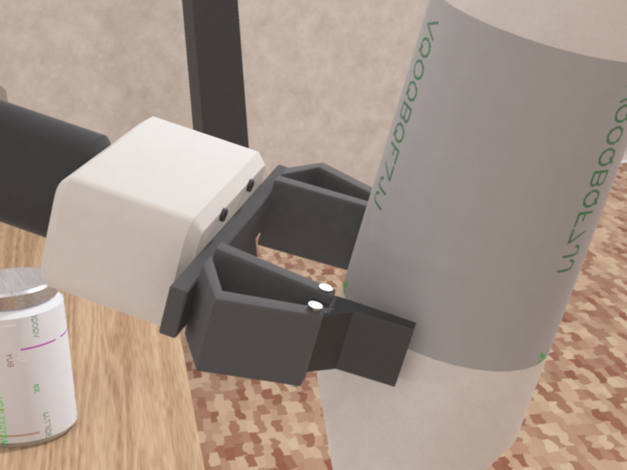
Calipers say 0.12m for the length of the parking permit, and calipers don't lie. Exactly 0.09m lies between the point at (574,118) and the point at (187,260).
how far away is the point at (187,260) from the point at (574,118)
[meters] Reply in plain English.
It comes to 0.09m.
